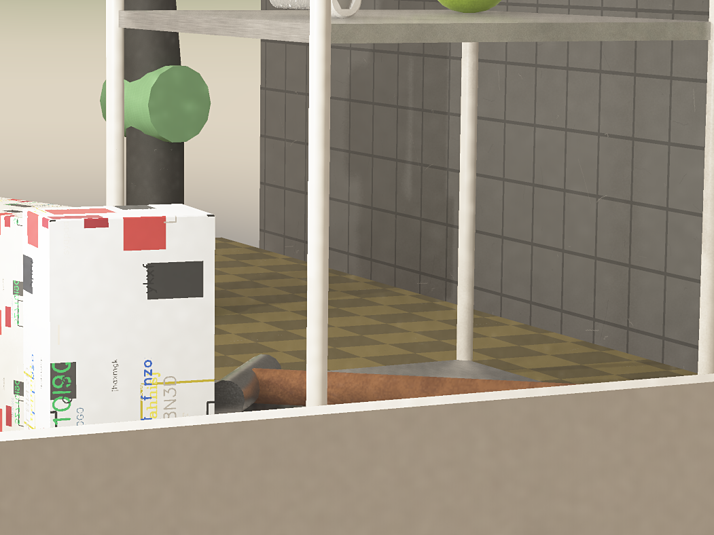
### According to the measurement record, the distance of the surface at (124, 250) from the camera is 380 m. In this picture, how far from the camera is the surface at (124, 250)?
It looks closer to 1.385 m, so I'd double-check that 380 m.

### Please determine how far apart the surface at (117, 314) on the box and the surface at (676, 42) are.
0.754 m

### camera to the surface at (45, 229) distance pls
1.374 m

